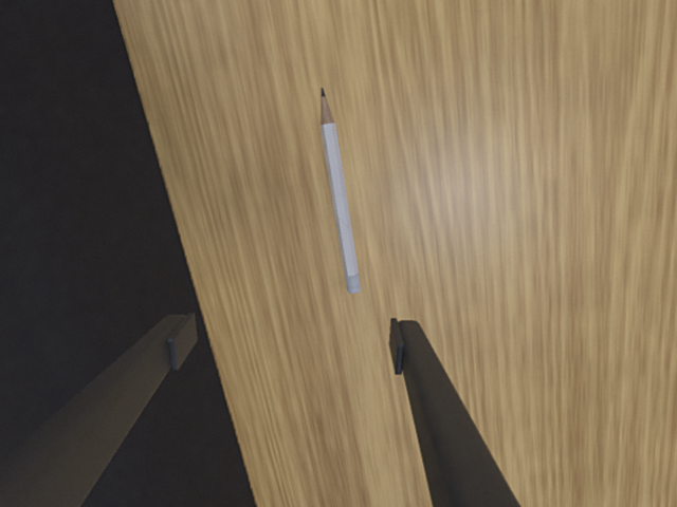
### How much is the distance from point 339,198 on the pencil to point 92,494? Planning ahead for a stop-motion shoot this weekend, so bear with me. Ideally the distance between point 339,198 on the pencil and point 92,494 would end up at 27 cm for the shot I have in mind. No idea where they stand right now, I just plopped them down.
32.7 cm

